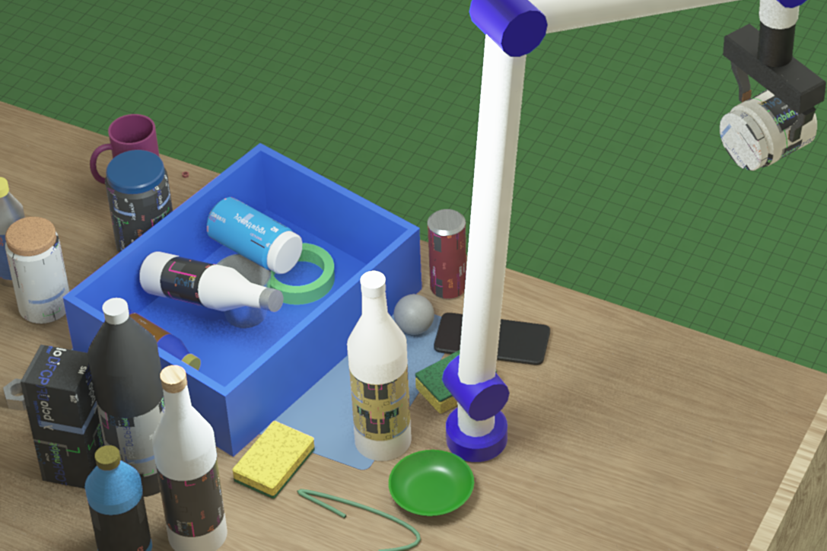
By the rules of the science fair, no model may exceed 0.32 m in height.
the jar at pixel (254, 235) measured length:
0.14 m
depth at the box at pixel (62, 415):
2.85 m
